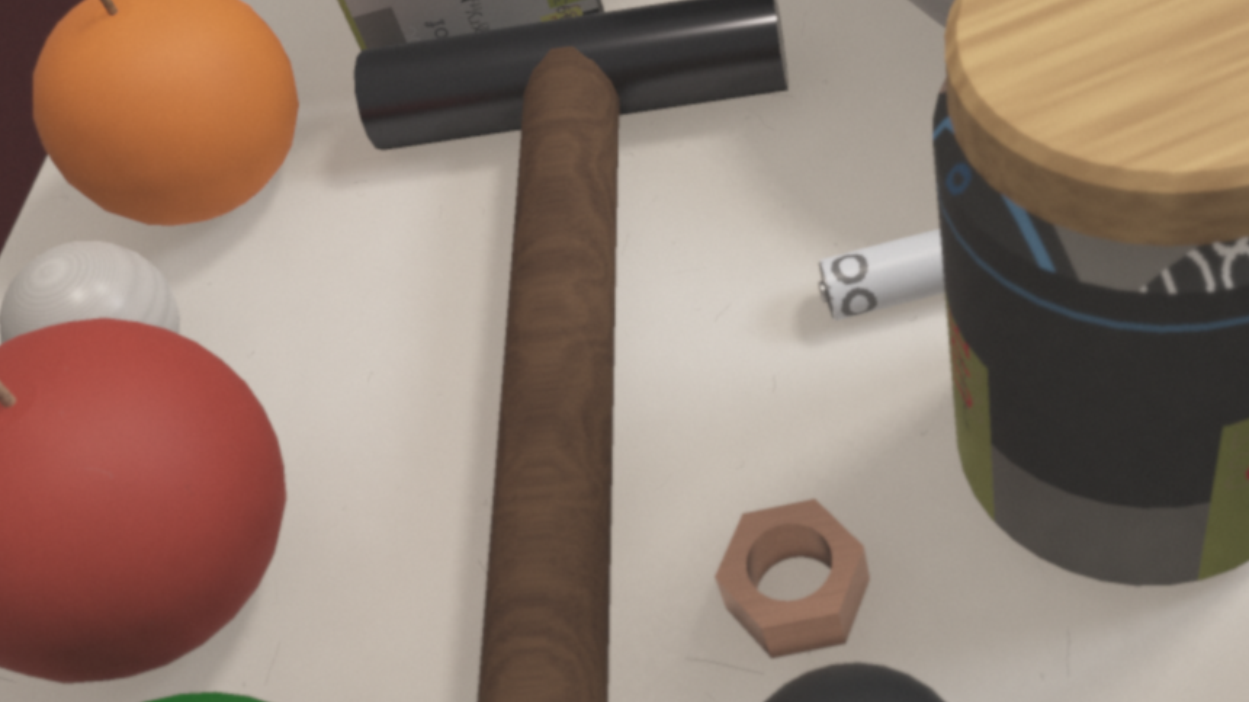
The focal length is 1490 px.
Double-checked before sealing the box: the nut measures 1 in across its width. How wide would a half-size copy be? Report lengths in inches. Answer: 0.5 in.
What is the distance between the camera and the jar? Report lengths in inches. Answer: 7.2 in.
